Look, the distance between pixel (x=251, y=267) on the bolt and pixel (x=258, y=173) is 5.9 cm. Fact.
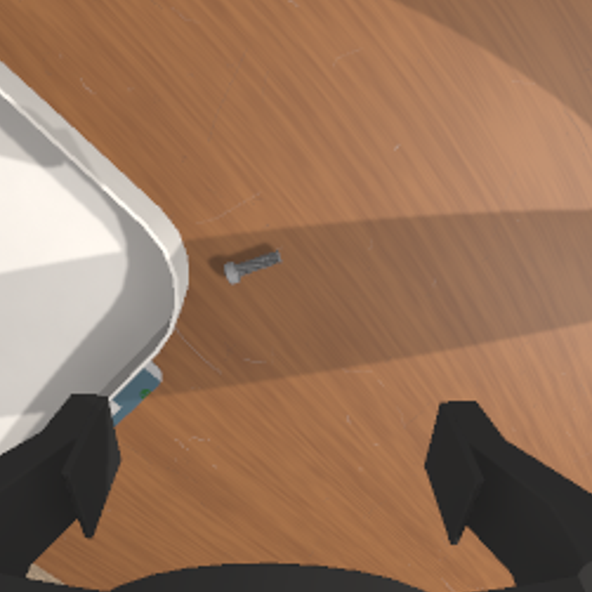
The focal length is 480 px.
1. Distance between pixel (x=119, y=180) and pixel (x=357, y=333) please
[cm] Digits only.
18.7
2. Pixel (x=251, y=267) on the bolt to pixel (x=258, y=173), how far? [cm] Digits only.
5.9
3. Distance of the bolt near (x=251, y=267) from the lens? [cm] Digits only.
29.8
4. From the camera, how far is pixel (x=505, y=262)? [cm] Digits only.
31.9
